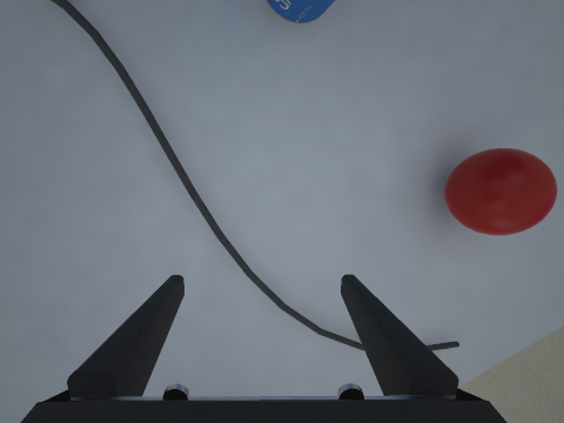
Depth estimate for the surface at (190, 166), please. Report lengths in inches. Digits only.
7.5
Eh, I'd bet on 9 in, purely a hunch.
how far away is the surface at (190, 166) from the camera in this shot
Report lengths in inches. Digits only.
7.5
